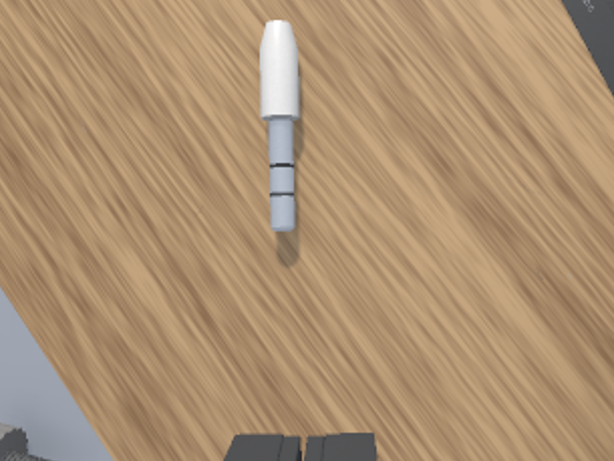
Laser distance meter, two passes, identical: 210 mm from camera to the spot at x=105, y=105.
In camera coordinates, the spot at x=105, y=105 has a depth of 210 mm.
